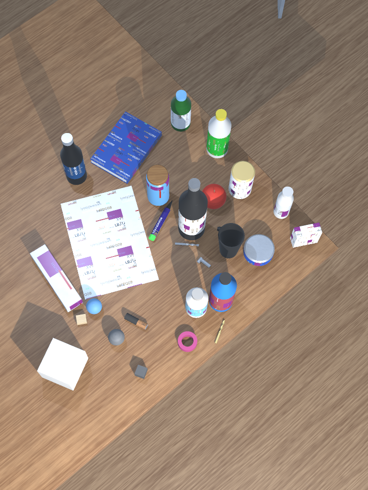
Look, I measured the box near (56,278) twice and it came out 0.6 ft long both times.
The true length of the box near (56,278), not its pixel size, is 0.6 ft.
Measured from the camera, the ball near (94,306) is 6.5 ft away.
